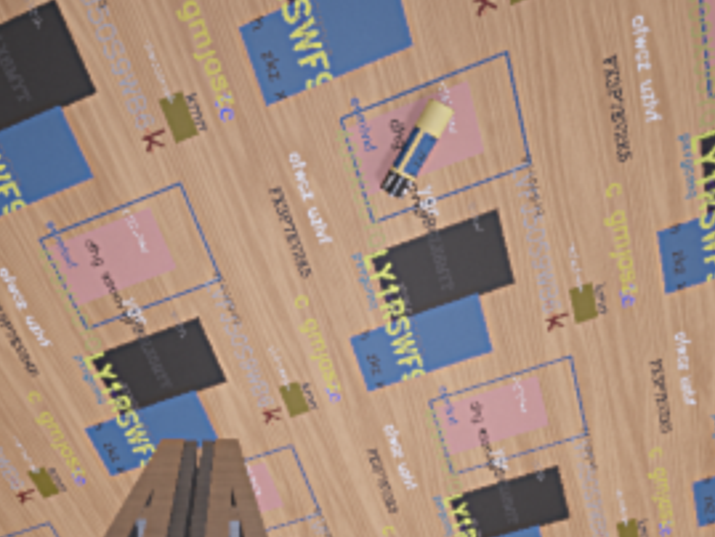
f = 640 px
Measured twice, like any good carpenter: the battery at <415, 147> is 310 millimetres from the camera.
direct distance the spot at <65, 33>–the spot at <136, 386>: 179 millimetres
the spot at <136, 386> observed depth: 337 millimetres
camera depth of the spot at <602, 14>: 318 millimetres
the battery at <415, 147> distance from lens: 310 millimetres
